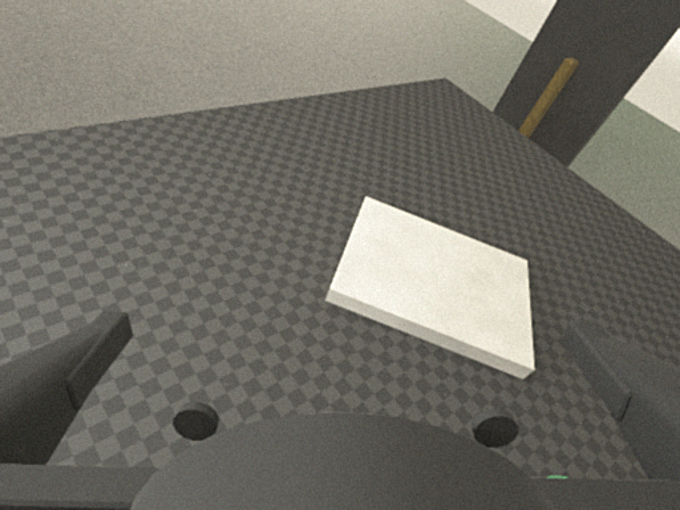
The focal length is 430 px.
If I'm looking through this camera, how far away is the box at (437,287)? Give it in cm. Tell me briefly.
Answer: 46 centimetres or so.
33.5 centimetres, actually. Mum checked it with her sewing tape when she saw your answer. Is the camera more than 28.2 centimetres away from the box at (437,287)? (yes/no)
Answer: Yes
